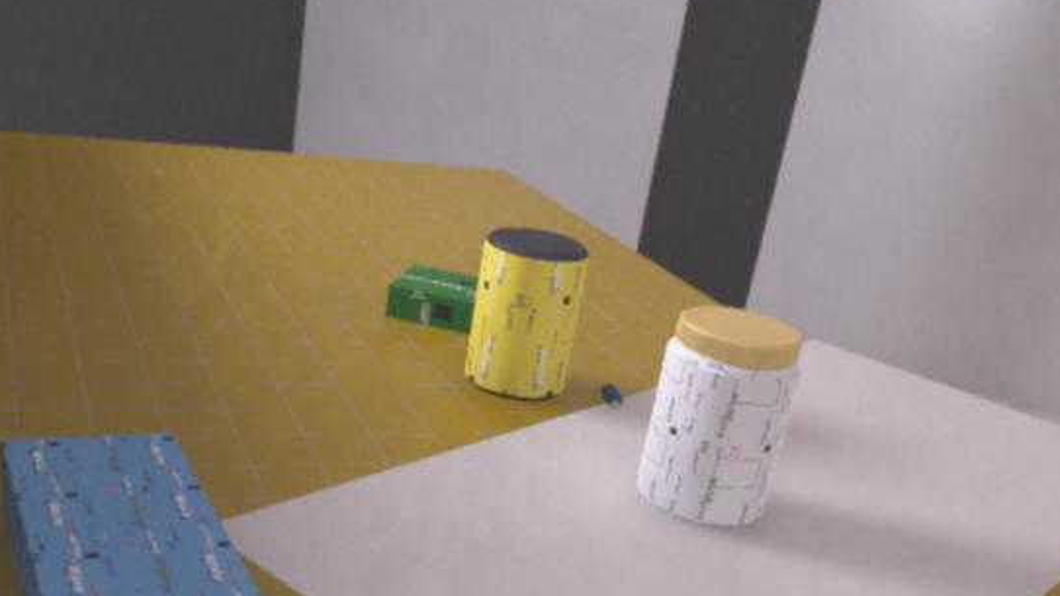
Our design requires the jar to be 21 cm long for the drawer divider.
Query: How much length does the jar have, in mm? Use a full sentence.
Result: The longest visible dimension of the jar is 130 mm.
